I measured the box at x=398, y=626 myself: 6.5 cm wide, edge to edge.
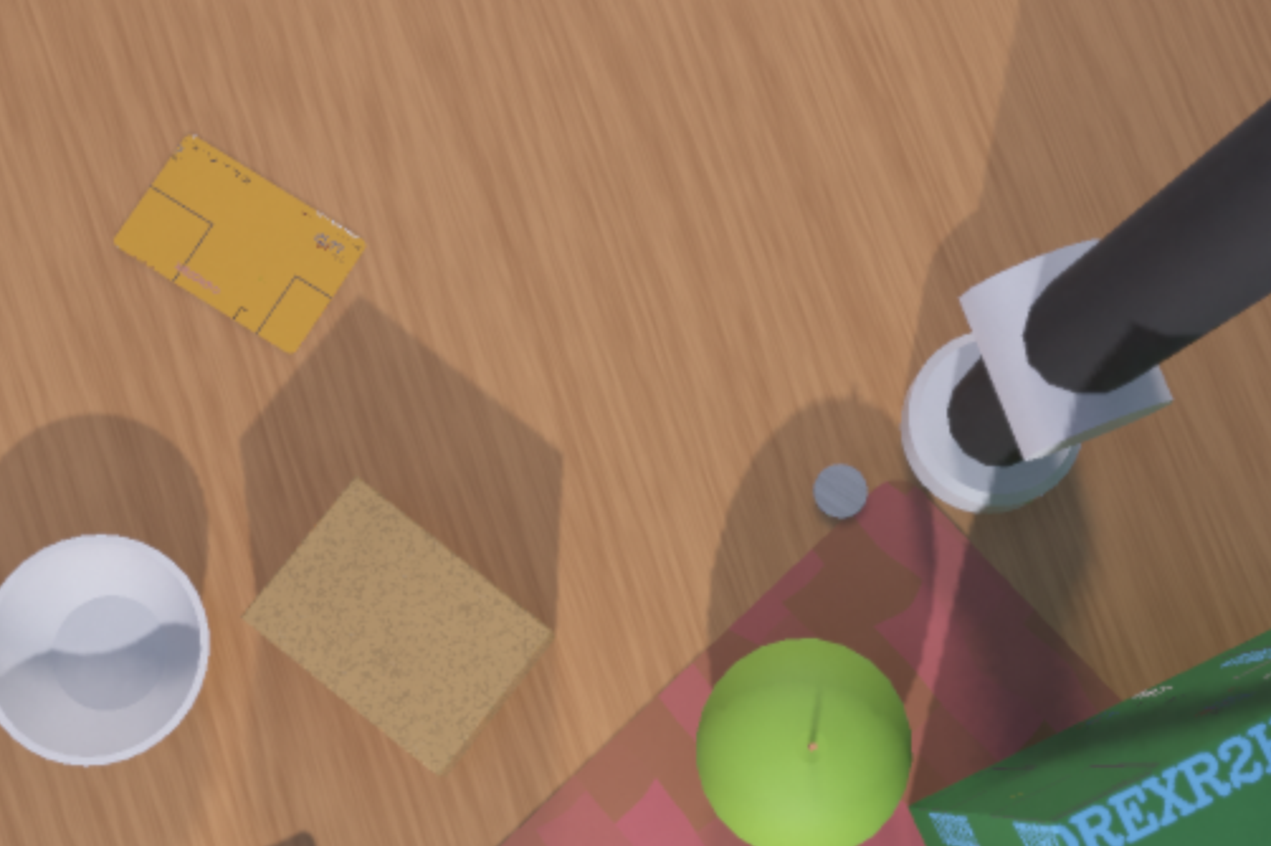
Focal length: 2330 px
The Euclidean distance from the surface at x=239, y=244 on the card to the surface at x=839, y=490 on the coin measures 25.6 cm.
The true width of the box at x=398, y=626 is 6.5 cm.
